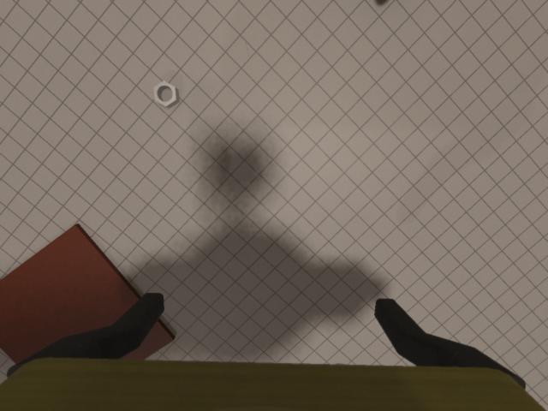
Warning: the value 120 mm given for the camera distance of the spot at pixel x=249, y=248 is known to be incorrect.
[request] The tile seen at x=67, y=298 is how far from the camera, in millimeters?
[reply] 144 mm
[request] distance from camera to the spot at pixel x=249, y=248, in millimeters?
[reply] 143 mm
